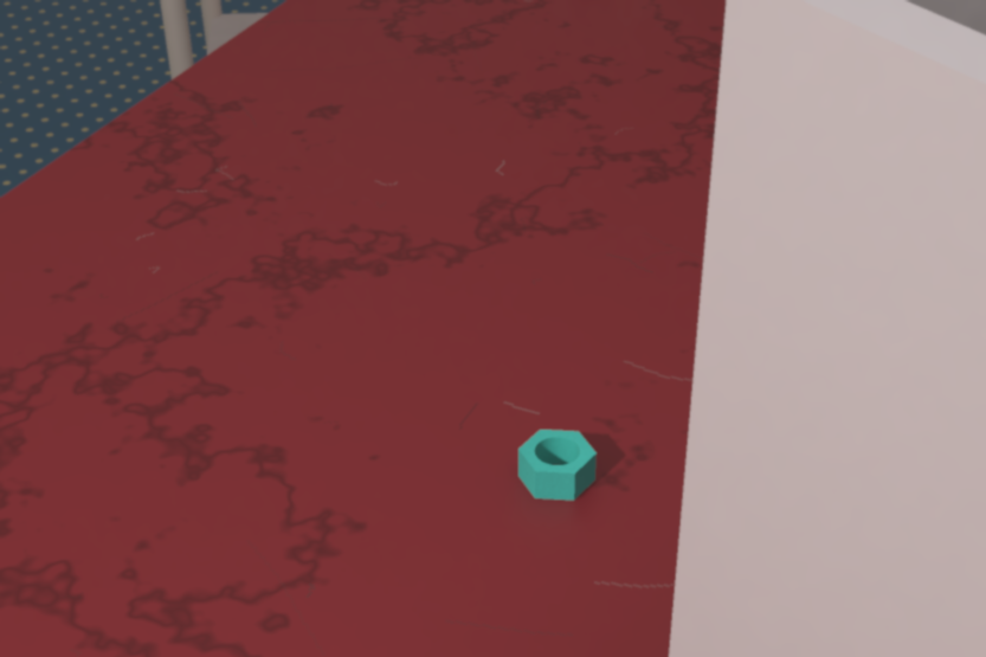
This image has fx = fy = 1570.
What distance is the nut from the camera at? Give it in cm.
The camera is 38.2 centimeters from the nut.

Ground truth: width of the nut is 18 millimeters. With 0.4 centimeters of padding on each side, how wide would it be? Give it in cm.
It works out to 2.6 centimeters.

